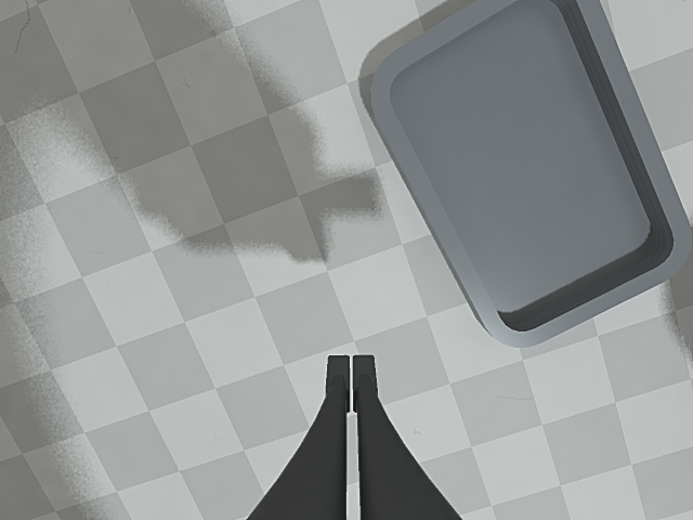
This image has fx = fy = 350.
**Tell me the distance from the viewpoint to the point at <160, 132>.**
15.7 cm.

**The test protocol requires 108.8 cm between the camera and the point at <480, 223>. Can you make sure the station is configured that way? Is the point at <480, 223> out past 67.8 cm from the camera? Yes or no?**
No.

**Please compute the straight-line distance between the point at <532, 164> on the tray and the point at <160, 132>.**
16.4 cm.

